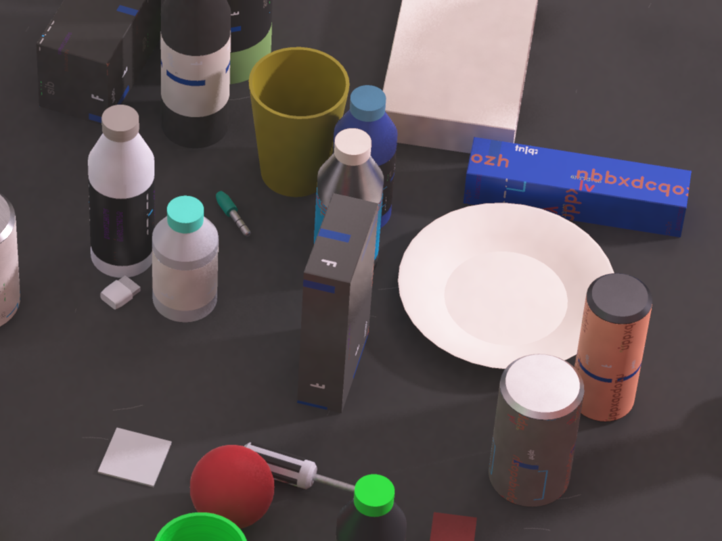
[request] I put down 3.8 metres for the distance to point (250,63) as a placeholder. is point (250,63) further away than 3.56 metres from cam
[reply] nope
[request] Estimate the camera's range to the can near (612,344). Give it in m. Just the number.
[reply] 2.4
